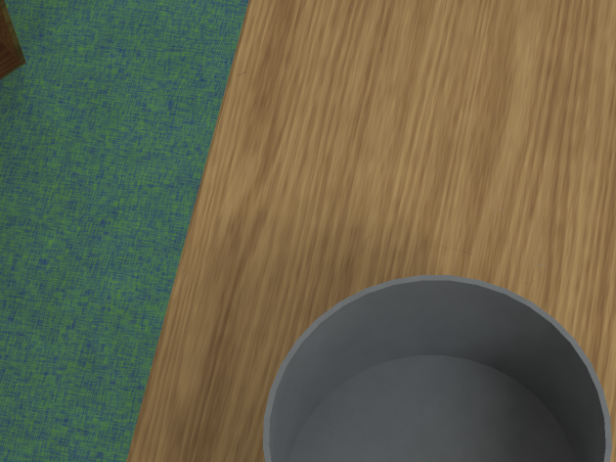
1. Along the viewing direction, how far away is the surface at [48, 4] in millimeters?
2164 millimeters
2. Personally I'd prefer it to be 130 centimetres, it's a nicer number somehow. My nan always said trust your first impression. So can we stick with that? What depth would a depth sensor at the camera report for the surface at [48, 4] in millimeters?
2164 millimeters
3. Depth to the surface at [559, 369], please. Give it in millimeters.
863 millimeters
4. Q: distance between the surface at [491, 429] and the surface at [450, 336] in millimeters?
56 millimeters
